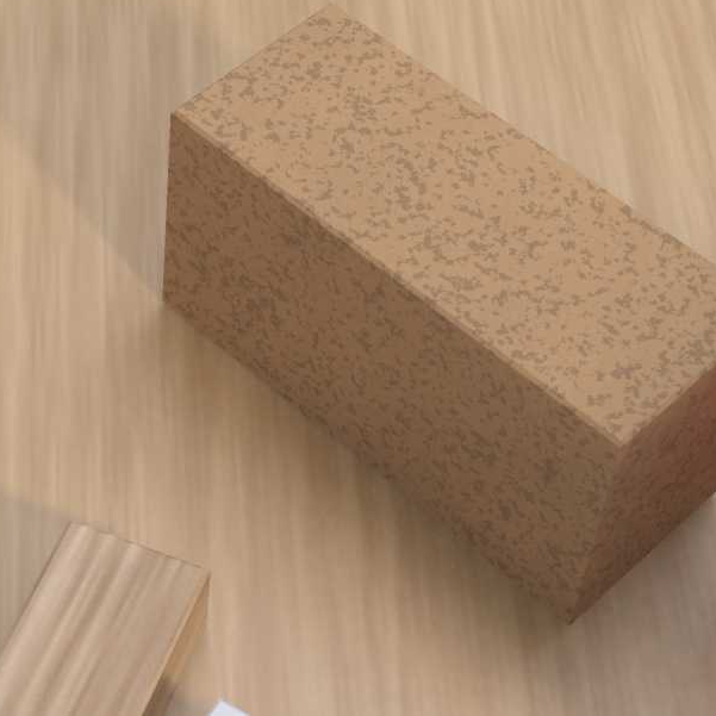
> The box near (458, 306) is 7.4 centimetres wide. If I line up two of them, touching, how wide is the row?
14.8 centimetres
